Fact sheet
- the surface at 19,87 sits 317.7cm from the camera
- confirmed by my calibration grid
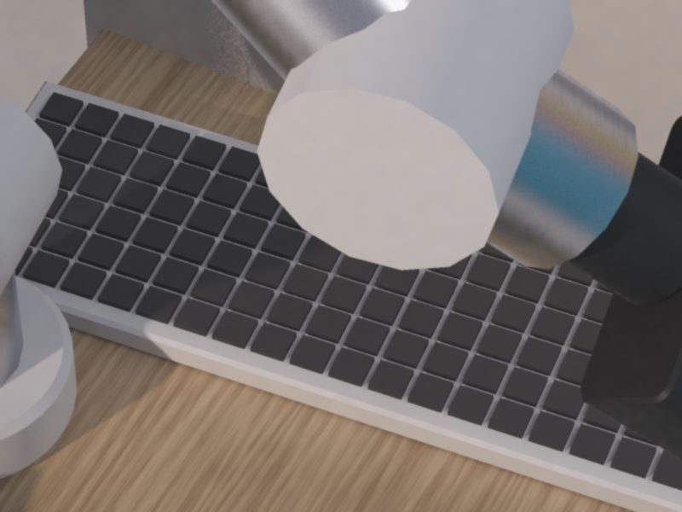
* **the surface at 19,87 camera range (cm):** 317.7
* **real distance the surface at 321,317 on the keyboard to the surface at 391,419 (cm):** 7.4
